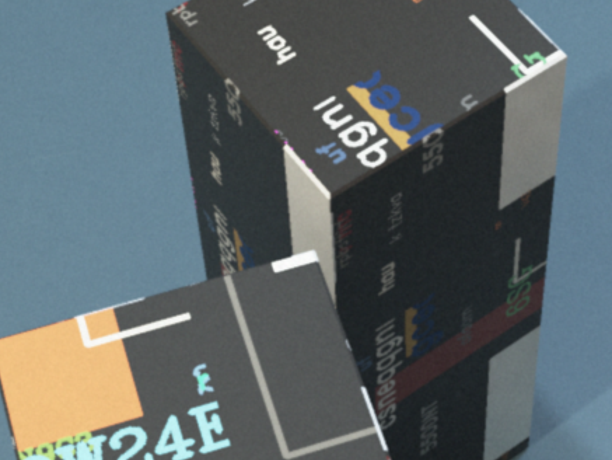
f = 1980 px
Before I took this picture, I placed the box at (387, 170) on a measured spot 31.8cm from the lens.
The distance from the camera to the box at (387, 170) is 31.8cm.
